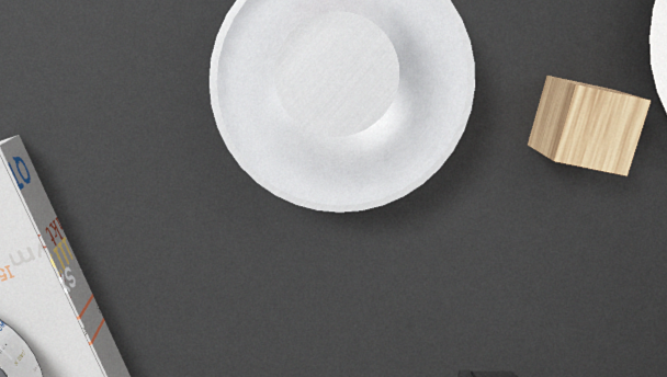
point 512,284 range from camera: 37 centimeters
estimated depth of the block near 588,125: 31 centimeters
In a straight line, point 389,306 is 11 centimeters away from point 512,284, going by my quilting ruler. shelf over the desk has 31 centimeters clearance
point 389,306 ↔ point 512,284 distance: 11 centimeters
